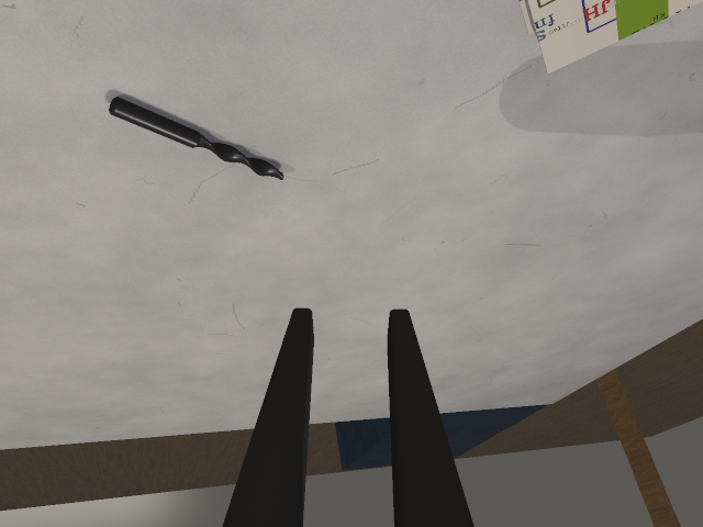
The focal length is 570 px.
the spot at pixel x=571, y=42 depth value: 173 millimeters
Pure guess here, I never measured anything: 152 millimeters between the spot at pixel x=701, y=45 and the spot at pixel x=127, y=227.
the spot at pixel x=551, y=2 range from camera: 159 millimeters
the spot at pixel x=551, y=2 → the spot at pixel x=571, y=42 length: 18 millimeters
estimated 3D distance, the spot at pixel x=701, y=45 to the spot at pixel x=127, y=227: 238 millimeters
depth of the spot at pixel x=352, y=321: 371 millimeters
